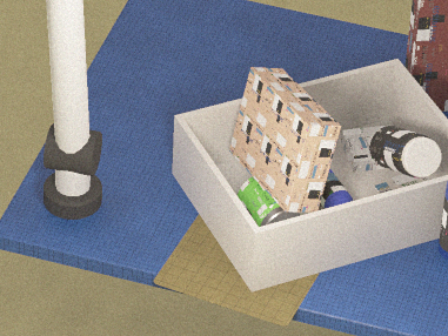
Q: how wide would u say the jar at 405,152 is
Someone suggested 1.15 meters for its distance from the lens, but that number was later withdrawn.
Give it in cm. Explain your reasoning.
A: Distance: about 380.4 cm
Opposite edges: (399, 171), (412, 132)
Apparent size = sqrt((412 - 399)^2 + (171 - 132)^2) = 41 px
Focal length: about 2430 px
Actual size = distance * apparent size / focal length = 380.4 * 41 / 2430 = 6.4 cm
